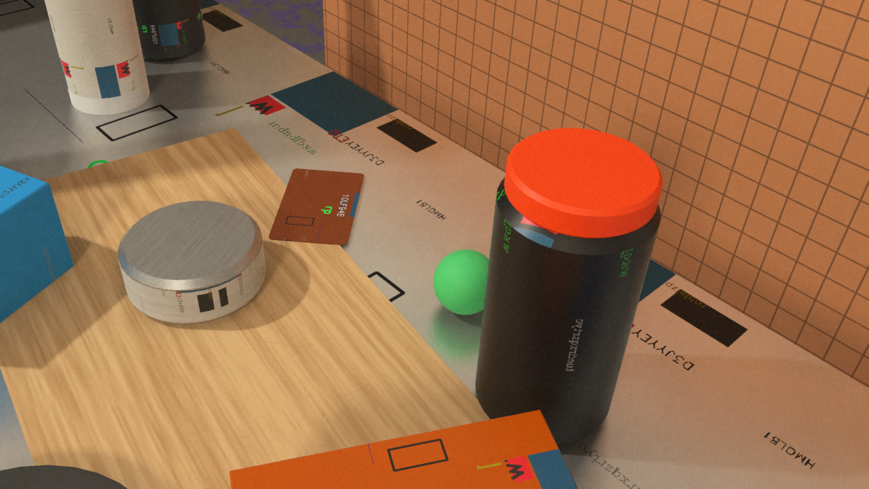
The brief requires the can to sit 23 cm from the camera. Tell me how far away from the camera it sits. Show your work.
True size ≈ 8.2 cm
Edge pixels: (123, 279), (262, 244)
Size in pixels = √((262 − 123)² + (279 − 244)²) = 143 px
Focal length ≈ 830 px
Depth = focal length × true size ÷ size in pixels = 830 × 8.2 ÷ 143 = 47.6 cm
